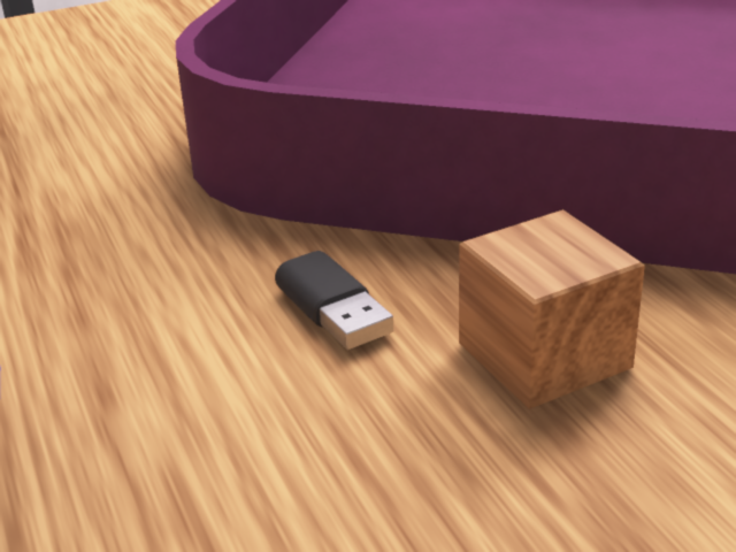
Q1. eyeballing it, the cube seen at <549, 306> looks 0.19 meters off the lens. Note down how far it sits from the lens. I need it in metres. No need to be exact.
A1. The camera is 0.2 meters from the cube seen at <549, 306>.

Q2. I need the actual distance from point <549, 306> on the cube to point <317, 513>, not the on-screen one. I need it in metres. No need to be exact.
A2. It comes to 0.06 meters.

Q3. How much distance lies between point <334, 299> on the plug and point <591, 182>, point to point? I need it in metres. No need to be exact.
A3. I'd say 0.07 meters.

